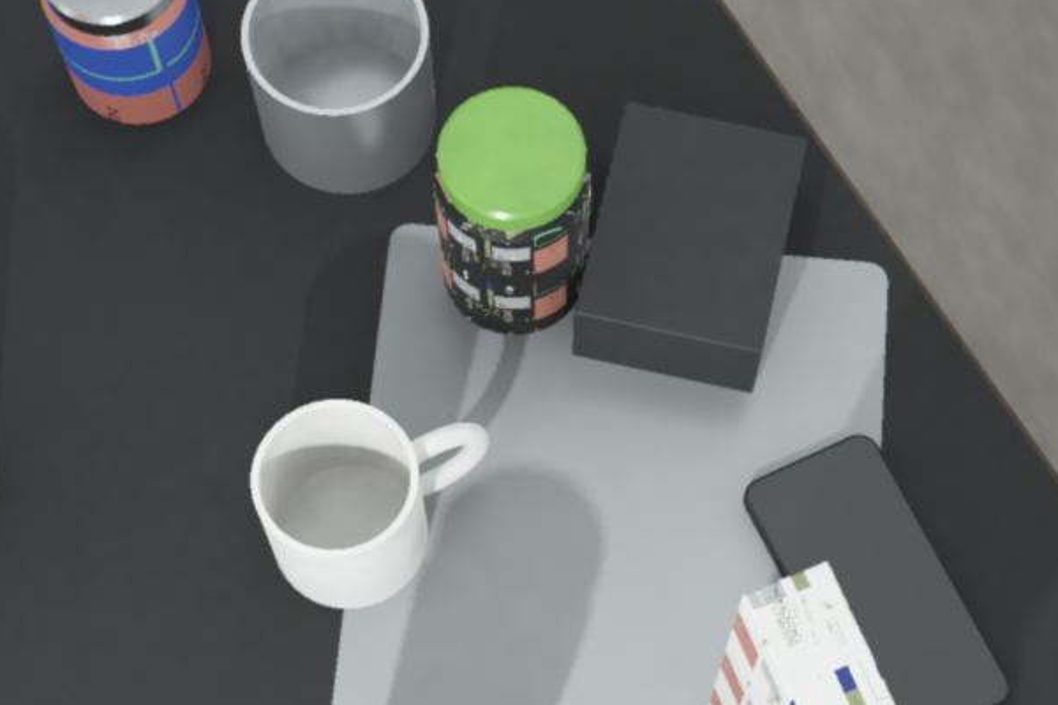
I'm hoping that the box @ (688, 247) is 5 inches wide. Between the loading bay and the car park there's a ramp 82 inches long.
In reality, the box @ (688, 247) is 3 inches wide.
